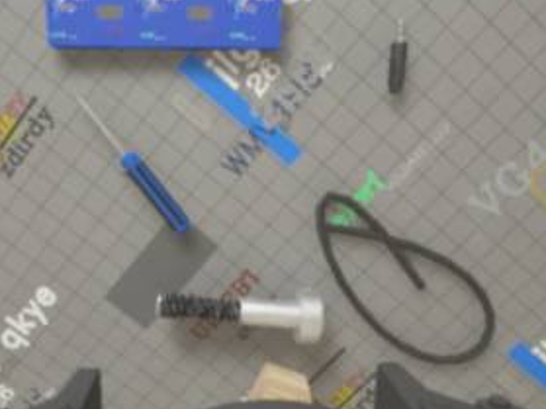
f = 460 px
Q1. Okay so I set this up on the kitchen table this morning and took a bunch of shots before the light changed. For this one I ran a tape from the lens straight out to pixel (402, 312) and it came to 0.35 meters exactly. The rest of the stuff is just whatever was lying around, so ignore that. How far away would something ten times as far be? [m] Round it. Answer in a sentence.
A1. It works out to 3.5 meters.

